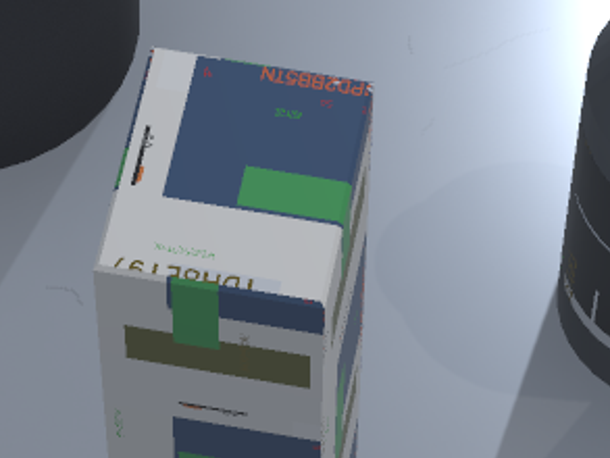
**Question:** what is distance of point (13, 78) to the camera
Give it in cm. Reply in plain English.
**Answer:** Its depth is about 76.9 cm.

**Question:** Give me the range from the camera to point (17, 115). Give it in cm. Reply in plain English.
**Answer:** Depth: 78.2 cm.

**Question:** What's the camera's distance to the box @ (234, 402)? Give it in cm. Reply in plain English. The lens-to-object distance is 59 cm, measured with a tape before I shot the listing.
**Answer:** That's given as 59 cm.

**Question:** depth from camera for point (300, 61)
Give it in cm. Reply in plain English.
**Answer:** The camera is 81.8 cm from point (300, 61).

